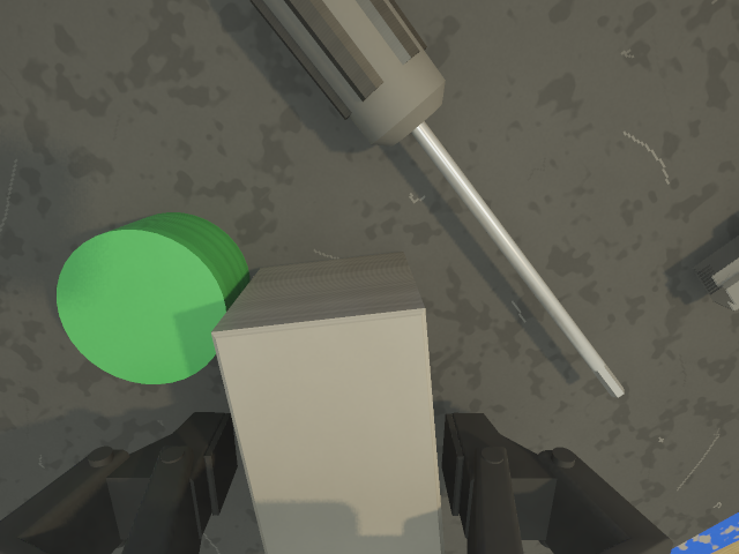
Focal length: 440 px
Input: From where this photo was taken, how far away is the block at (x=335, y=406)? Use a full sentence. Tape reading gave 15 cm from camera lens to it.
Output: In camera coordinates, the block at (x=335, y=406) has a depth of 15 cm.
